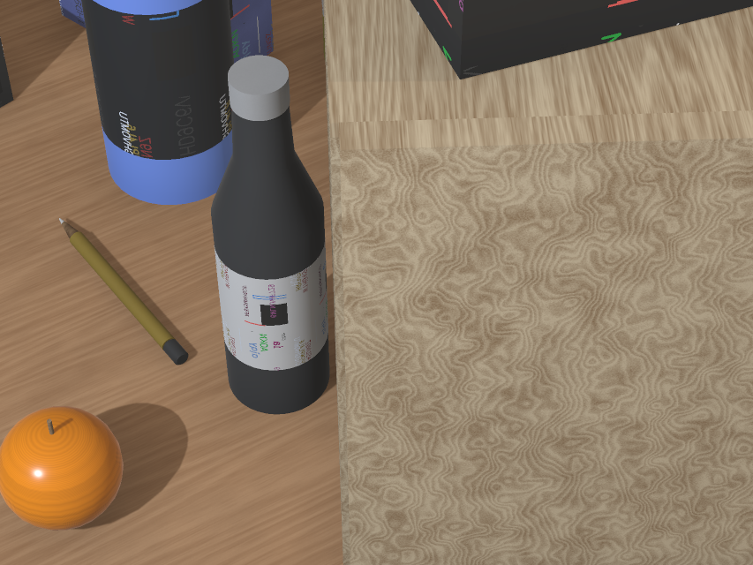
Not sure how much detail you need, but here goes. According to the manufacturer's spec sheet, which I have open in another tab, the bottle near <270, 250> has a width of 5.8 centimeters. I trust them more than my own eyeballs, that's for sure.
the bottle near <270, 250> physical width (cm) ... 5.8
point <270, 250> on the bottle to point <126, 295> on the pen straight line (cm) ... 18.1
